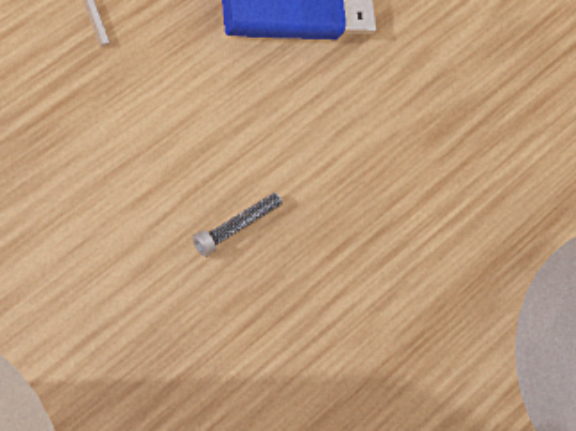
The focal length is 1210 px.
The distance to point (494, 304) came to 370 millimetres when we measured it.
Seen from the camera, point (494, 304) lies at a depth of 370 millimetres.
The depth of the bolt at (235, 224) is 346 millimetres.
